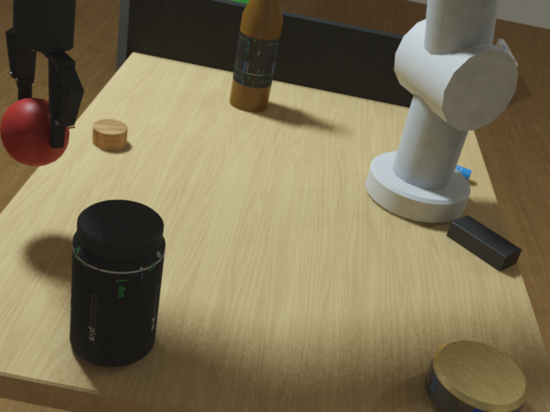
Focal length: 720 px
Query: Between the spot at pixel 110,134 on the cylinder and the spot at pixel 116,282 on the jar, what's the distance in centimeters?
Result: 39.2 centimeters
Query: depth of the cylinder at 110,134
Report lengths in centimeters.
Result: 90.6 centimeters
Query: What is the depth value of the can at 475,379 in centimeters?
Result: 61.9 centimeters
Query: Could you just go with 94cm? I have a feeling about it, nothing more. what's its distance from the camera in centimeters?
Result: 61.9 centimeters
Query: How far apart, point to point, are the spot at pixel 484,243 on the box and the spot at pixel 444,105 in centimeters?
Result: 16.8 centimeters
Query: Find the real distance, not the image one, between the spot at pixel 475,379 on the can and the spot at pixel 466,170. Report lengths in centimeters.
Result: 44.7 centimeters
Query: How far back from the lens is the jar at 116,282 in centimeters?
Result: 55.3 centimeters
